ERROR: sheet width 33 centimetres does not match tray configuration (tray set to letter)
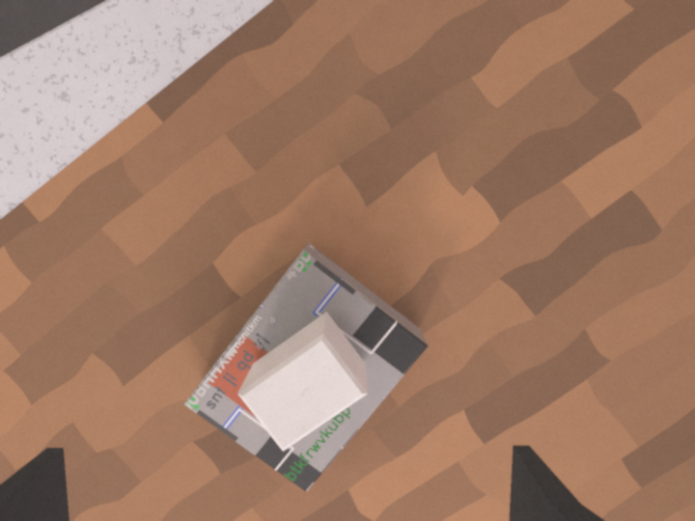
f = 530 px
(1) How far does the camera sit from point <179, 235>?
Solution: 24 centimetres
